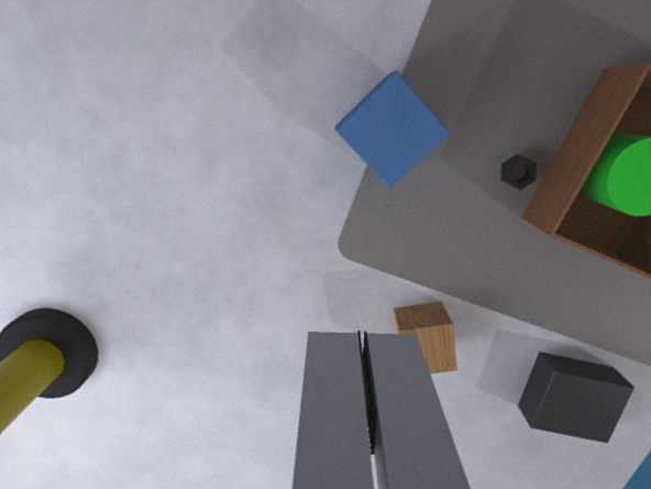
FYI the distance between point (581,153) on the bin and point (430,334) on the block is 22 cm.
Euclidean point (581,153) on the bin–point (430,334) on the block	22 cm
